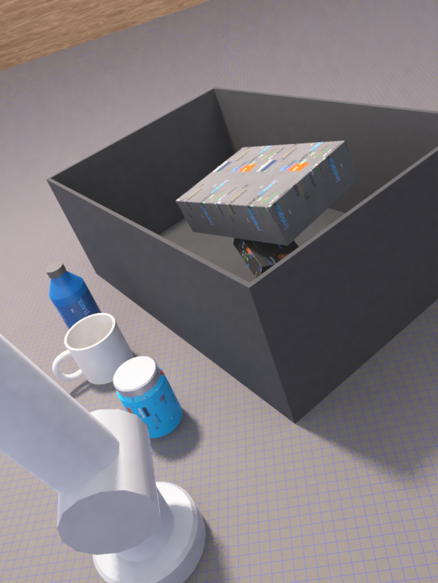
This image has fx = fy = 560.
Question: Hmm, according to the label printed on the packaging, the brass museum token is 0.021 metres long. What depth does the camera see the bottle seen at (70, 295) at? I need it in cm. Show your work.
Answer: True span ≈ 10.4 cm
Endpoints: (52, 263), (83, 318)
Apparent span = √((83 − 52)² + (318 − 263)²) = 63 px
Depth = focal length × true span ÷ apparent span = 560 × 10.4 ÷ 63 = 92.4 cm
